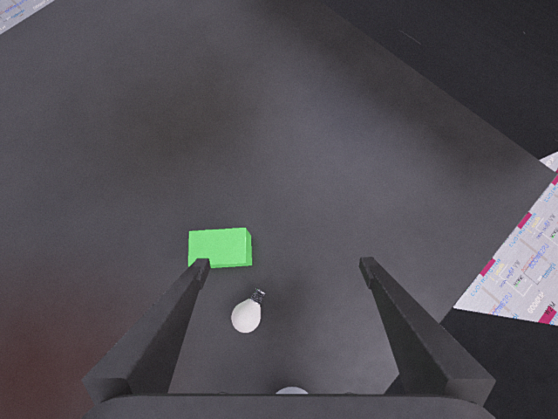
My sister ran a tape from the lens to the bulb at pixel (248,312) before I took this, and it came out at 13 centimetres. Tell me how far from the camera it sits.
The camera is 13 centimetres from the bulb at pixel (248,312).
